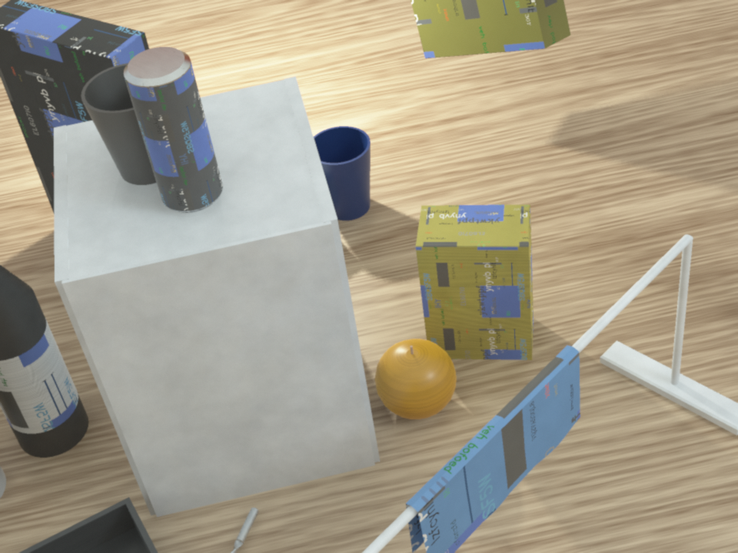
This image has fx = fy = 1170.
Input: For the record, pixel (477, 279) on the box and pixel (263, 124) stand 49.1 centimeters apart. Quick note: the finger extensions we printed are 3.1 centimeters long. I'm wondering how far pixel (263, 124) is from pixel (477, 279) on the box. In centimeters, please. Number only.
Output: 49.1
